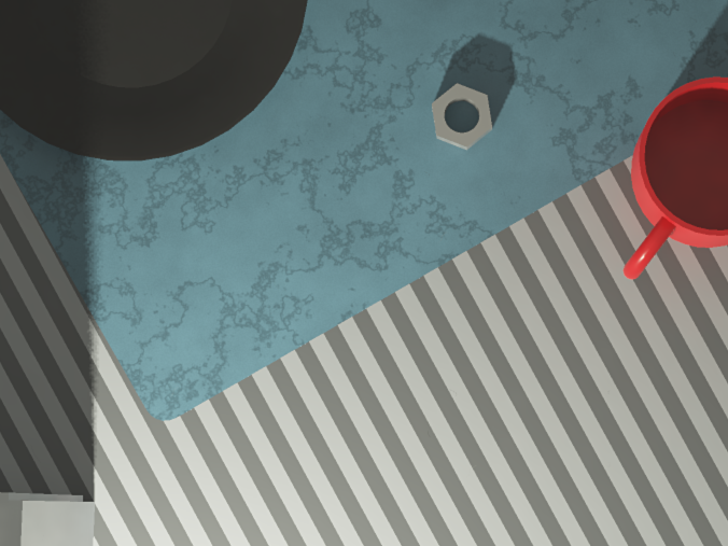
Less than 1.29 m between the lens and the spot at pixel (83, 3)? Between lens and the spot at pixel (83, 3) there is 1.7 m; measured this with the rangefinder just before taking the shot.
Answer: No.
